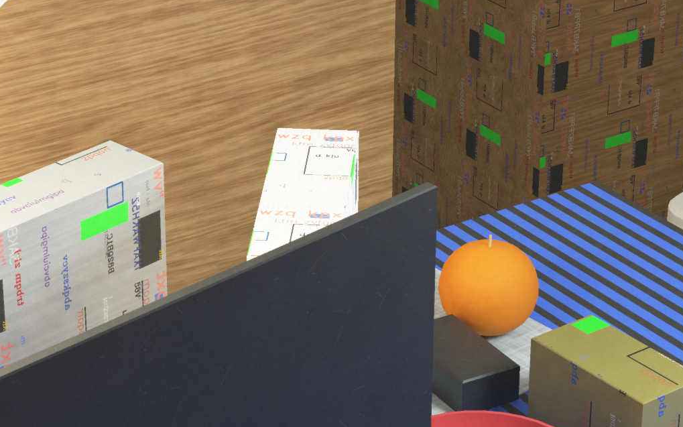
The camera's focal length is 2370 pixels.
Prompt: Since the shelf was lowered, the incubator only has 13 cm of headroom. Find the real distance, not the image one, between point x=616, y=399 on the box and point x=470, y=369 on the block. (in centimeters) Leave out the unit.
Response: 15

